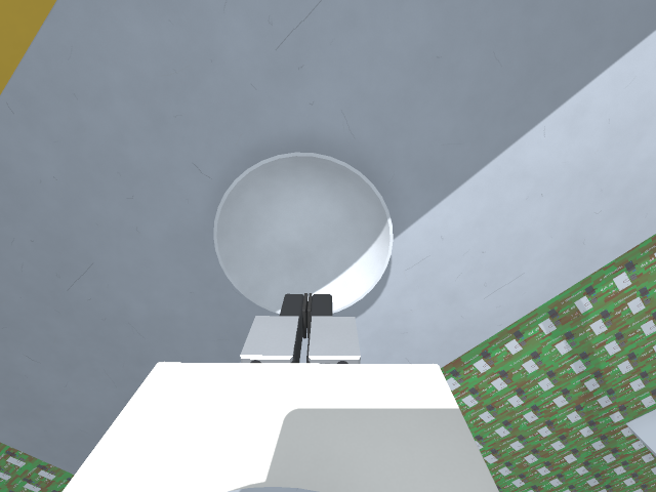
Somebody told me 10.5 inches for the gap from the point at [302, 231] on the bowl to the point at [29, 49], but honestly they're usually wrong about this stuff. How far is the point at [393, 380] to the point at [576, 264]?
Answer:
~14.3 inches
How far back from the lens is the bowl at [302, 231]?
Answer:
~12.4 inches
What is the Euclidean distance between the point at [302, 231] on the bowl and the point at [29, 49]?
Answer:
~10.9 inches
